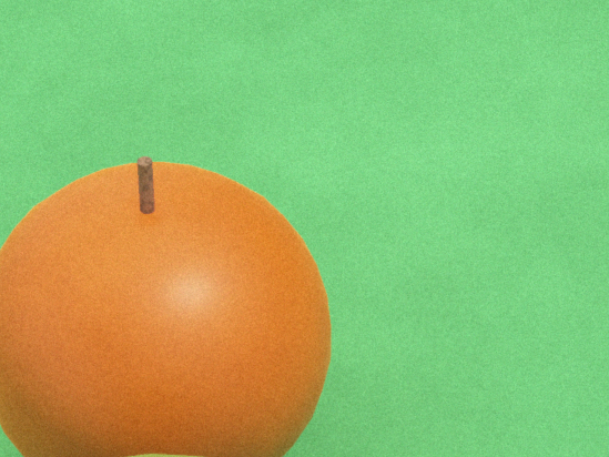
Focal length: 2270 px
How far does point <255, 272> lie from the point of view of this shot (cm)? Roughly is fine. Close to 37 centimetres.
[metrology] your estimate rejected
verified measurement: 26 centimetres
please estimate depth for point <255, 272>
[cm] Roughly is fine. I'll go with the given 26 centimetres.
